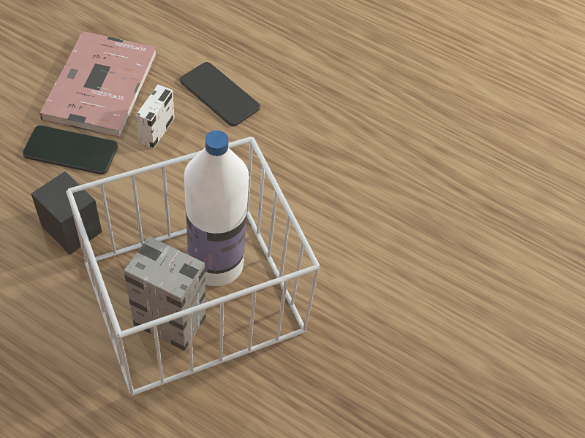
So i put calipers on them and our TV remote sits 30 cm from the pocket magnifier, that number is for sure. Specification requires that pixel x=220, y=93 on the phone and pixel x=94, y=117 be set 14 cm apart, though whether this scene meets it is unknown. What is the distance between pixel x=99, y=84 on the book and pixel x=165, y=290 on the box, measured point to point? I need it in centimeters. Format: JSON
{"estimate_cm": 54.3}
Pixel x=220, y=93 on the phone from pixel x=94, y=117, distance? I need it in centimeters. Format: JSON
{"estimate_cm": 23}
